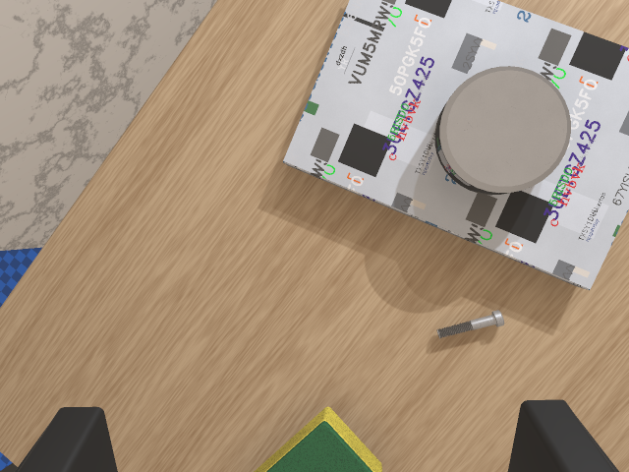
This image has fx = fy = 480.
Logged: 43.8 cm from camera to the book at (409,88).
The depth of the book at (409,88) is 43.8 cm.
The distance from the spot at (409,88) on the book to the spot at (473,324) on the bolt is 22.7 cm.
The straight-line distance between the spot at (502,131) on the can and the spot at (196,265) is 31.5 cm.
